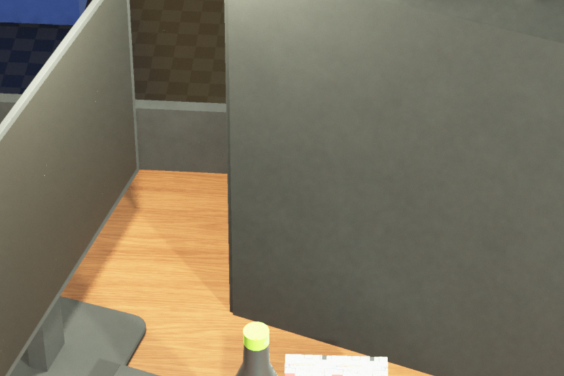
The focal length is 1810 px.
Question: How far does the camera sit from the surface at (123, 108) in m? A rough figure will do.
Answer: About 2.4 m.

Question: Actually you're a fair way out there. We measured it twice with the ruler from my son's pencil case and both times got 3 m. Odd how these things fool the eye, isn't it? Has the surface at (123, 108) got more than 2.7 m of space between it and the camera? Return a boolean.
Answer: true

